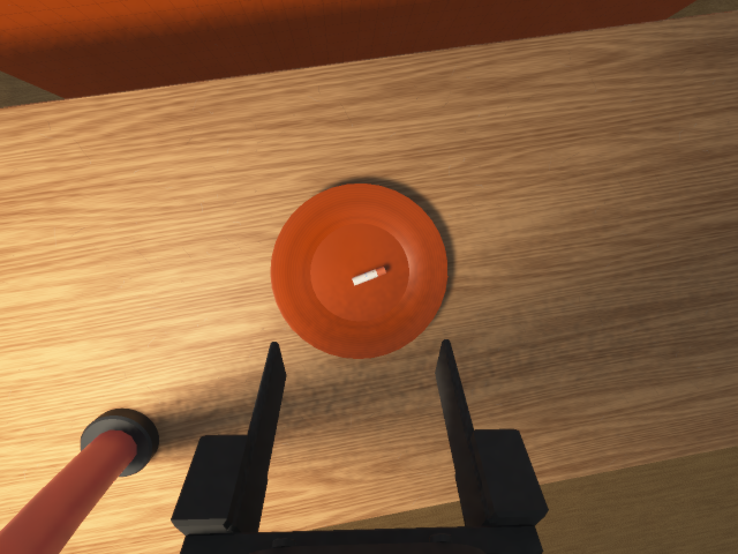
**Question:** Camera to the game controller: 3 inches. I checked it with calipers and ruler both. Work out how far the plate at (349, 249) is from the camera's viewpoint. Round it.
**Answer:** roughly 17 inches

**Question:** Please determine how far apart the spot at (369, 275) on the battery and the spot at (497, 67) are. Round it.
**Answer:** roughly 12 inches

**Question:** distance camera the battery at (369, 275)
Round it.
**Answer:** roughly 17 inches

